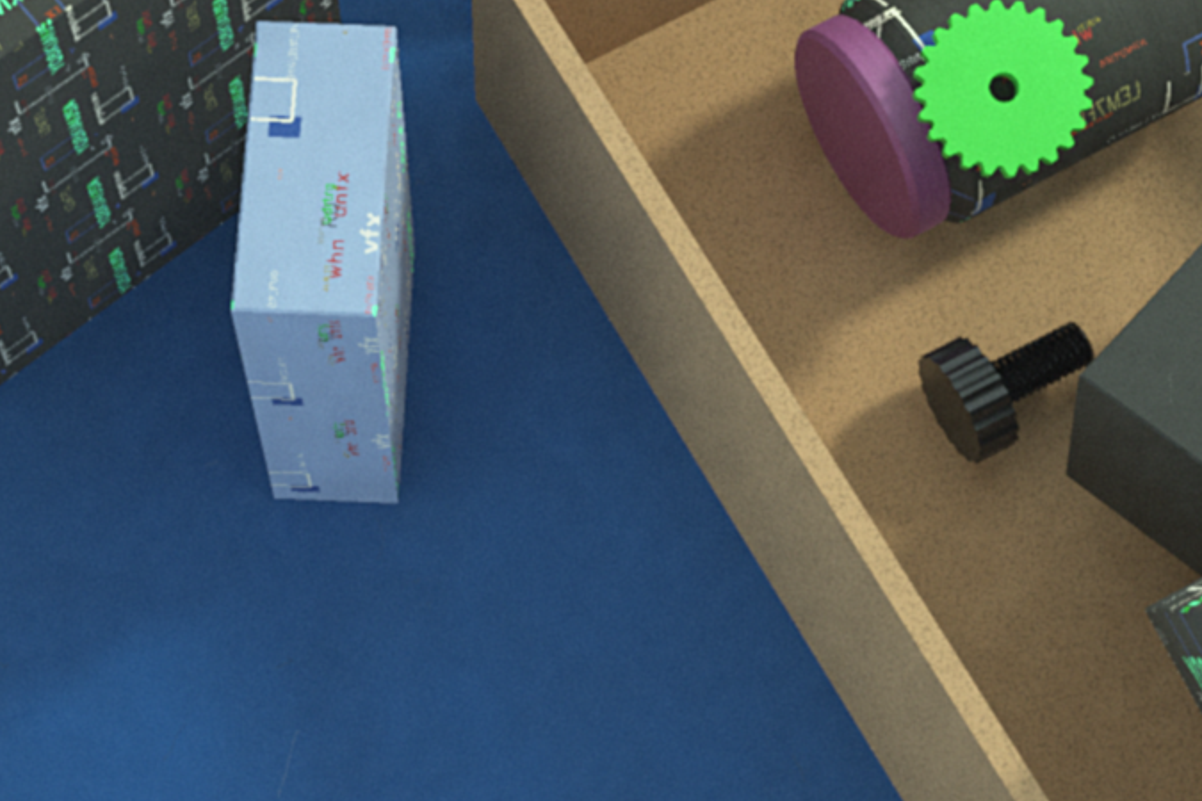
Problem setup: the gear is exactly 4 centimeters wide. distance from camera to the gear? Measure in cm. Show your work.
Physical size = 4.0 cm, as given
Endpoints: (942, 142), (1062, 35)
Size in the image = sqrt((1062 - 942)^2 + (142 - 35)^2) = 161 px
Focal length: about 3130 px
Distance = focal length * physical size / size in the image = 3130 * 4.0 / 161 = 77.8 cm
